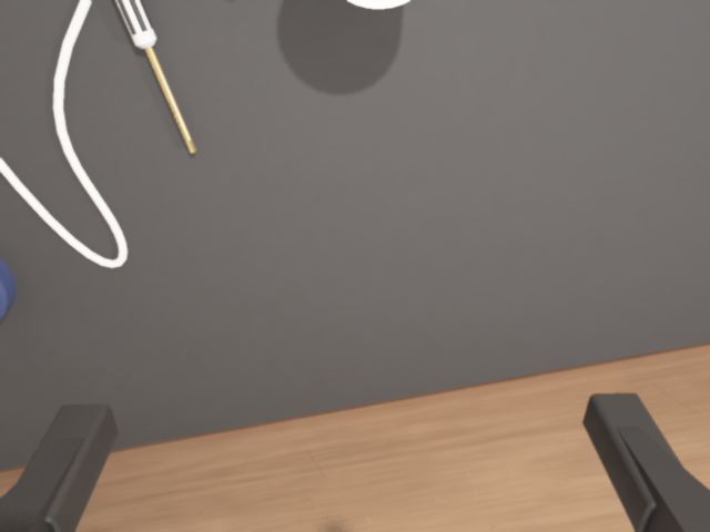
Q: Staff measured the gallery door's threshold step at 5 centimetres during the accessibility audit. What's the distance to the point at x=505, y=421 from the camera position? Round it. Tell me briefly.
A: Somewhere near 56 centimetres.
